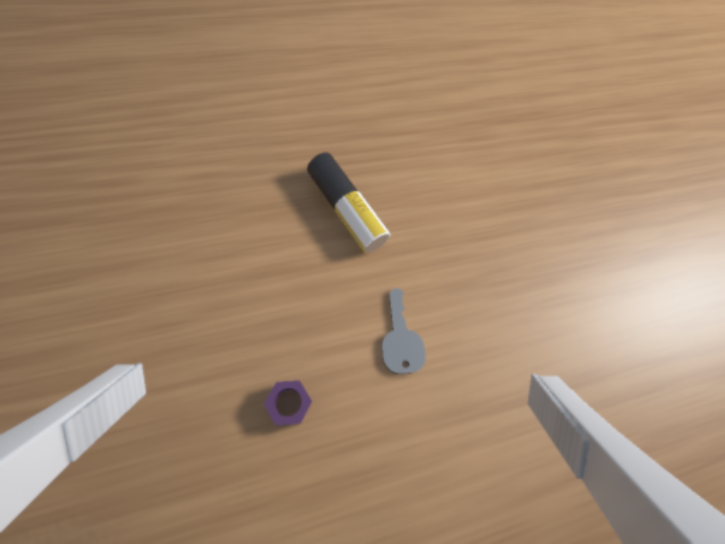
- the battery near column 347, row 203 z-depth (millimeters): 214
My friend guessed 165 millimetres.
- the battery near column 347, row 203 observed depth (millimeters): 214
